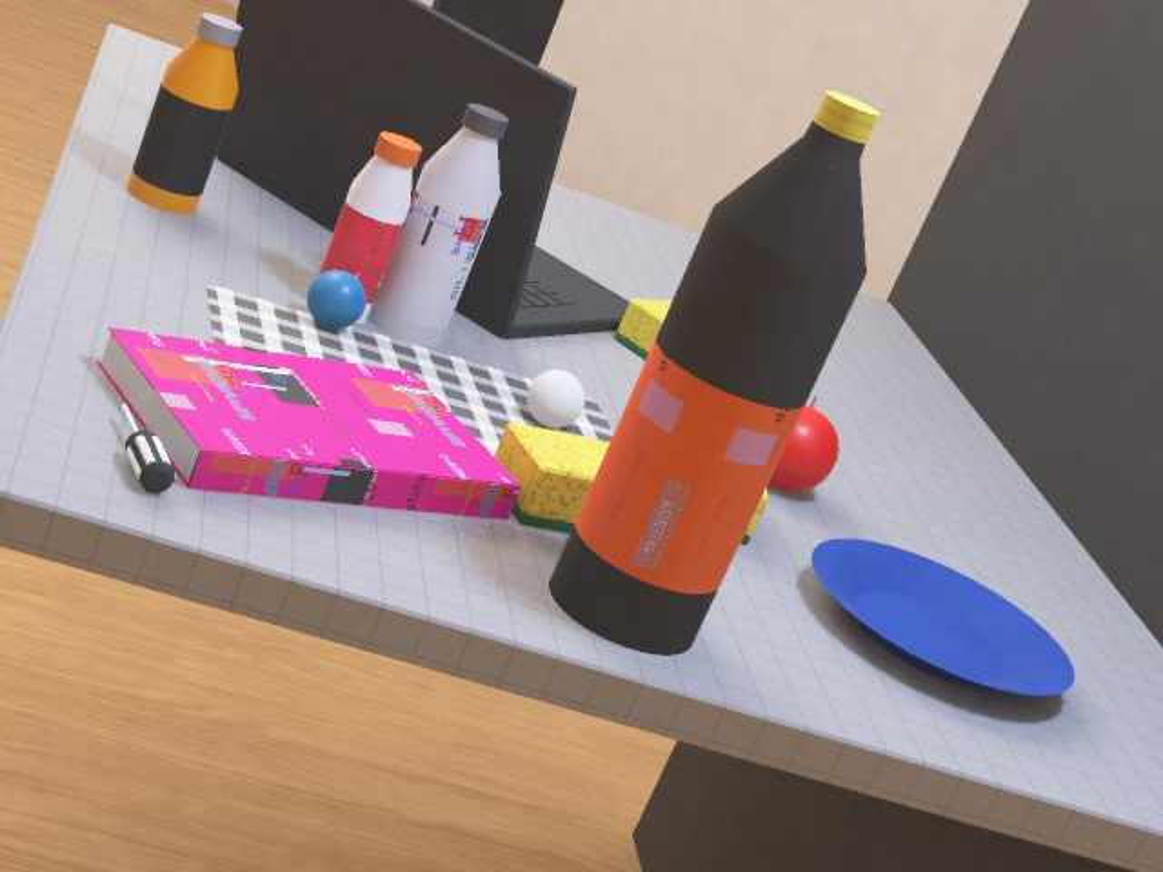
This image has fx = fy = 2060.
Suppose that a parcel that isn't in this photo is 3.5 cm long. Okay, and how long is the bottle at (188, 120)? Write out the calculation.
Depth ≈ 146.3 cm
Endpoints: (159, 207), (222, 17)
Span in the image = √((222 - 159)² + (207 - 17)²) = 200 px
True span = depth × span in the image / focal length = 146.3 × 200 / 2060 = 14.2 cm
